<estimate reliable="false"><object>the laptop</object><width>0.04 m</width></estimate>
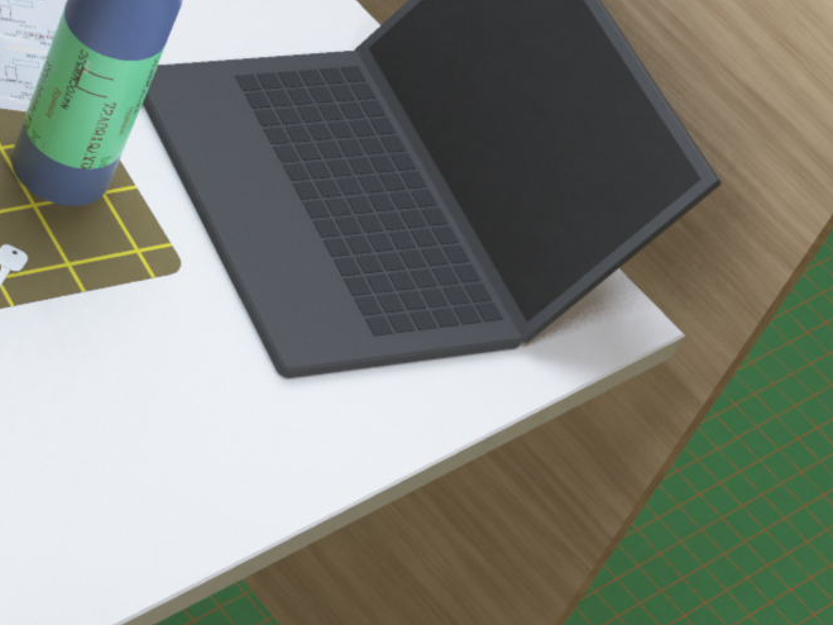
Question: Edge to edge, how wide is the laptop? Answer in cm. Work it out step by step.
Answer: Depth ≈ 201.3 cm
Opposite edges: (222, 264), (637, 56)
Apparent size = sqrt((637 - 222)^2 + (264 - 56)^2) = 464 px
Focal length ≈ 2750 px
True size = depth * apparent size / focal length = 201.3 * 464 / 2750 = 34.0 cm
